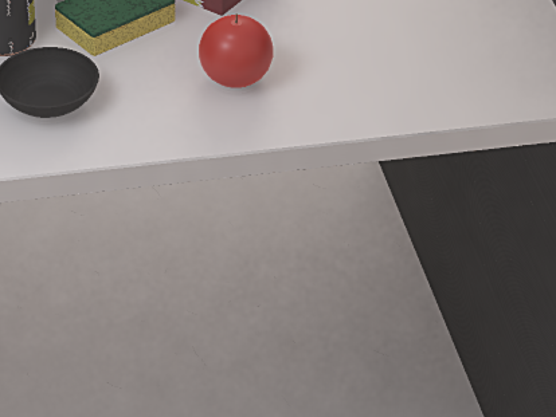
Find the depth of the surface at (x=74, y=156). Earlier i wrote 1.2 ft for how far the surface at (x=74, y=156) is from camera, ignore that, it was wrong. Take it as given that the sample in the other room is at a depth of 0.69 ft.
6.2 ft
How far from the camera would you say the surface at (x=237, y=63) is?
6.3 ft
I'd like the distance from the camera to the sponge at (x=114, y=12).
6.6 ft
